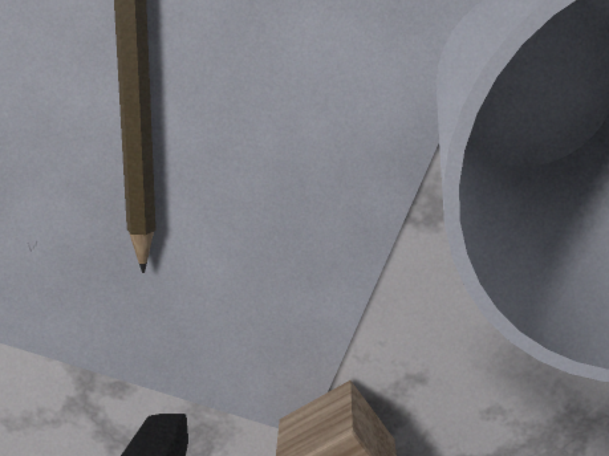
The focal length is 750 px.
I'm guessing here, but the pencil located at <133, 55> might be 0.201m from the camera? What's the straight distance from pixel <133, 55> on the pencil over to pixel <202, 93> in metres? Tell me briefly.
roughly 0.025m

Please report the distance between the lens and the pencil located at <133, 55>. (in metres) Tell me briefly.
0.231m.

